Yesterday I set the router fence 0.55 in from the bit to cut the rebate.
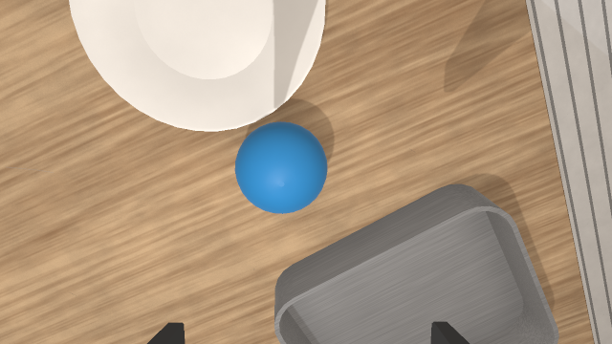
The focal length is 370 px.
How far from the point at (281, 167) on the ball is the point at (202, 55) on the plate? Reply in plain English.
They're about 4.6 in apart.
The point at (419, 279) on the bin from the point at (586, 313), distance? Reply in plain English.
It's about 8.1 in.
